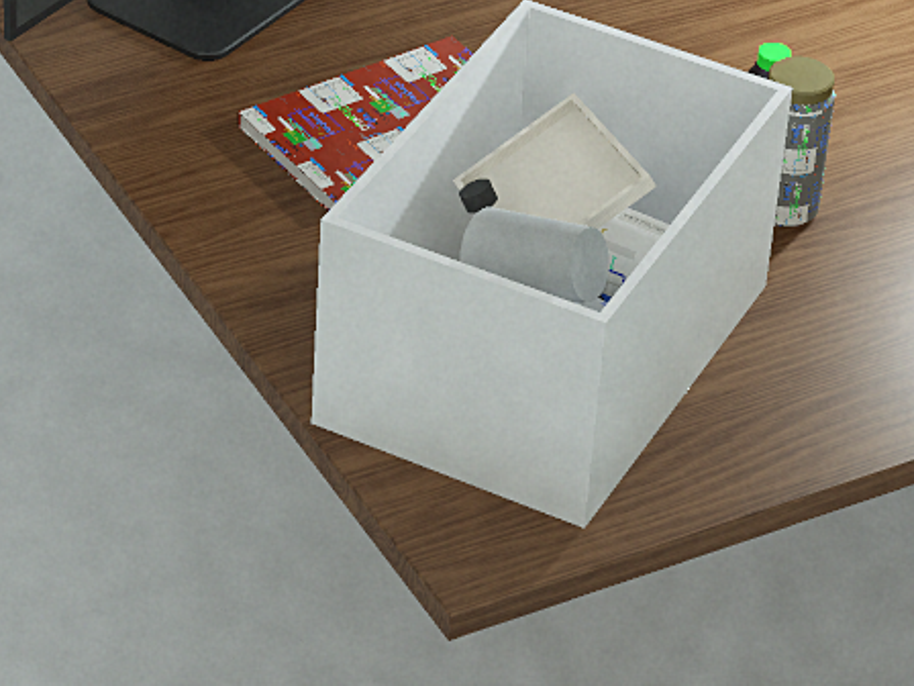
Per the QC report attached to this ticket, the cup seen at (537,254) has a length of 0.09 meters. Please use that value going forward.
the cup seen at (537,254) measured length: 0.09 meters
